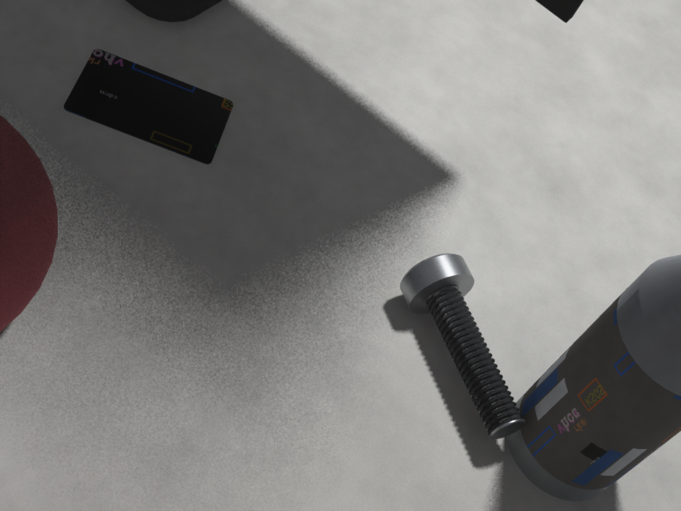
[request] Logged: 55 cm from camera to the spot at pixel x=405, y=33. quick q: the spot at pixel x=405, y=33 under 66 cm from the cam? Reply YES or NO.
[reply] YES.
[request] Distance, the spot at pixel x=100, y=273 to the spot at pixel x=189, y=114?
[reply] 10 cm
